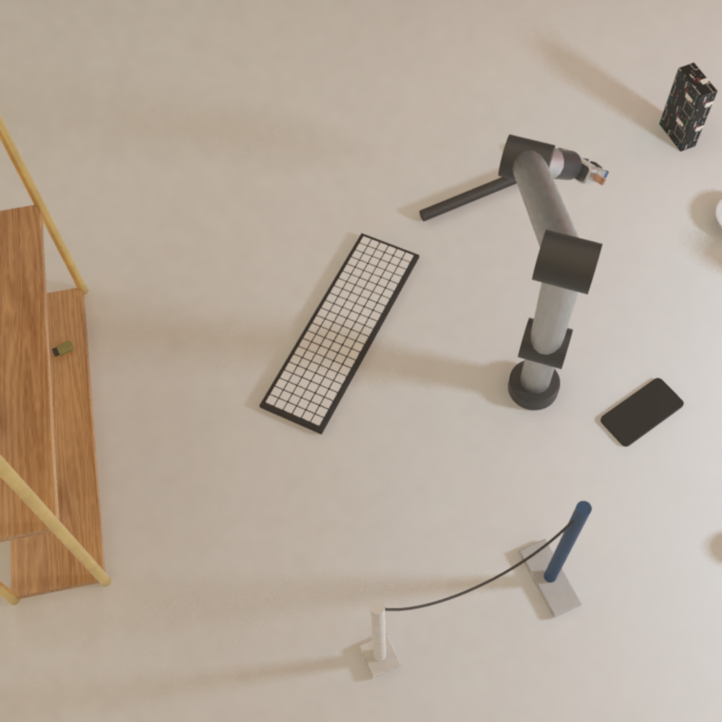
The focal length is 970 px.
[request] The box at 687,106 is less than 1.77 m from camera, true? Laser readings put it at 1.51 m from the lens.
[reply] Yes.
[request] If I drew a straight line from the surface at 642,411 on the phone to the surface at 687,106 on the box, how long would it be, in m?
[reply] Roughly 0.51 m.
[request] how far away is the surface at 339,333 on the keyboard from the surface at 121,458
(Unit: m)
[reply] Roughly 0.35 m.
